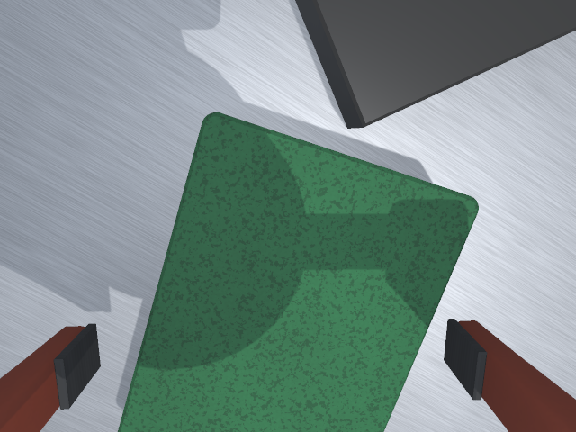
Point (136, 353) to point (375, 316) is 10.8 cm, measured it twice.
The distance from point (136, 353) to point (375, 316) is 10.8 cm.
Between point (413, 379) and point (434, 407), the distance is 1.9 cm.
